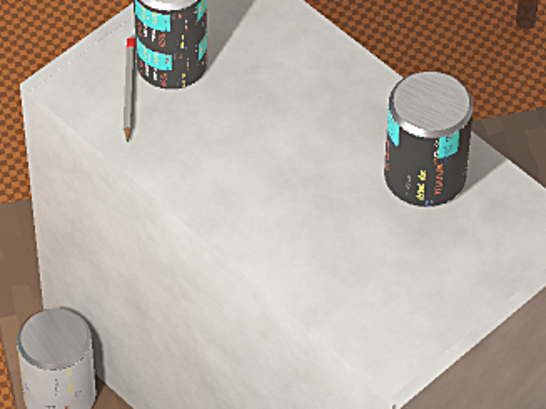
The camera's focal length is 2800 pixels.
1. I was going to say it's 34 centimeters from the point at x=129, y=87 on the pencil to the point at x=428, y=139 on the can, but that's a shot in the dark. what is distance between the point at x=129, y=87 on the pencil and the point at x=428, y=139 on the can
approx. 31 centimeters
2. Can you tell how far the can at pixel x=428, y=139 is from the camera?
approx. 243 centimeters
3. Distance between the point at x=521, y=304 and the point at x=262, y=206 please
approx. 25 centimeters
